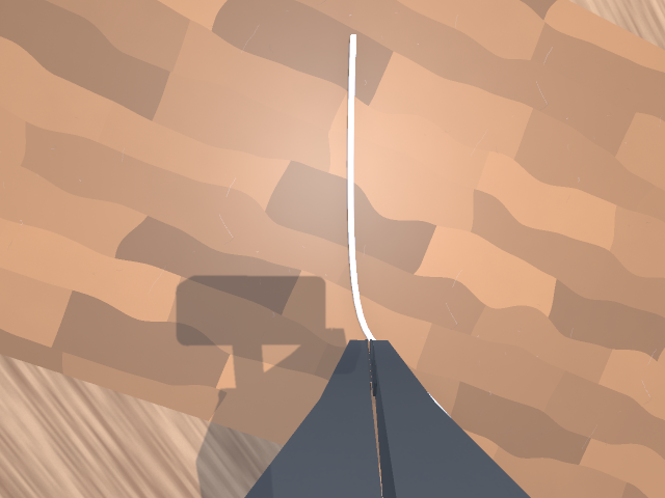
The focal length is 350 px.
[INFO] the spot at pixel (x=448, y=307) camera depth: 22.4 centimetres
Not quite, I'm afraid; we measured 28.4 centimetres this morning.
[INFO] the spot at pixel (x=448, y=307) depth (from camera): 28.4 centimetres
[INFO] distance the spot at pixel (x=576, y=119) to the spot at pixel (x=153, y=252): 35.4 centimetres
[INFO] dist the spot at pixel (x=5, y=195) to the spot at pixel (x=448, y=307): 34.4 centimetres
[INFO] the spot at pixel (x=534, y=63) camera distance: 27.8 centimetres
